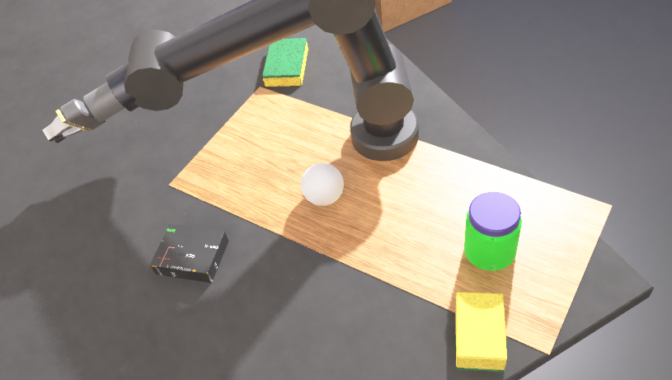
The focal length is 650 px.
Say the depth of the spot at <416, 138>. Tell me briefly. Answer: Estimated at 1070 millimetres.
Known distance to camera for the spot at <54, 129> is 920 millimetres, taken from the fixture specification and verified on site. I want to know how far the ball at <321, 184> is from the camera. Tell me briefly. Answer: Depth: 889 millimetres.
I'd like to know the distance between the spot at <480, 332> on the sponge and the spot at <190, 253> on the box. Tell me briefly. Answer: I get 395 millimetres.
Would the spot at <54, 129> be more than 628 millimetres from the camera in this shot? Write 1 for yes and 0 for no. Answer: 1
